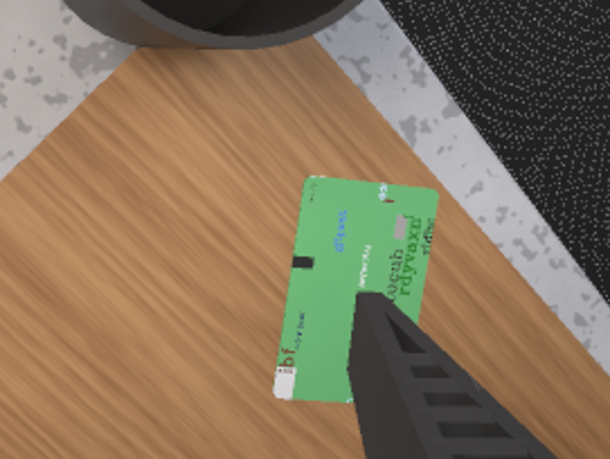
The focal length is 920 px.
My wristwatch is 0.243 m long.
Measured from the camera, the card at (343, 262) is 0.353 m away.
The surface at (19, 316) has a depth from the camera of 0.317 m.
